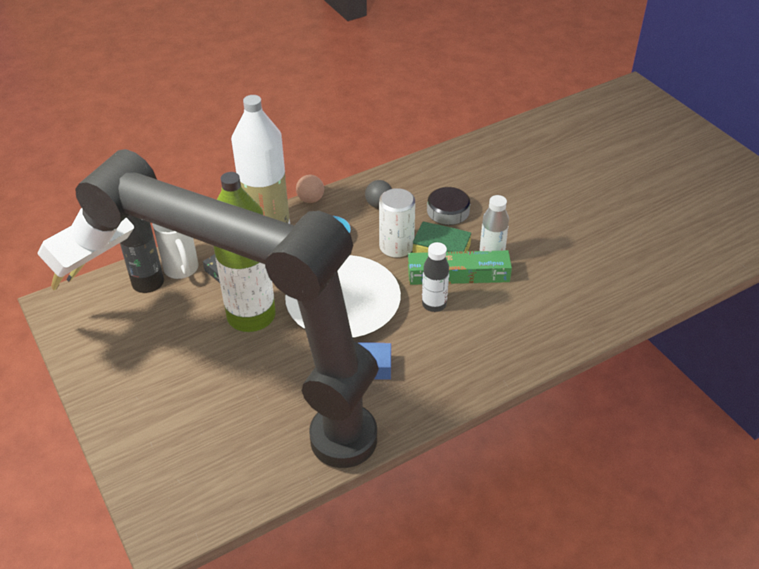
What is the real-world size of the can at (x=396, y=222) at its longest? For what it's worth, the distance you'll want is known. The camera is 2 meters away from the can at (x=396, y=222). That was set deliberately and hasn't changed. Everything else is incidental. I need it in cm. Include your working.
Depth ≈ 200.0 cm (your figure)
Edges: (397, 188), (397, 256)
Size in pixels = 256 - 188 = 68 px
Focal length ≈ 900 px
Physical size = depth · size in pixels / focal length = 200.0 · 68 / 900 = 15.1 cm
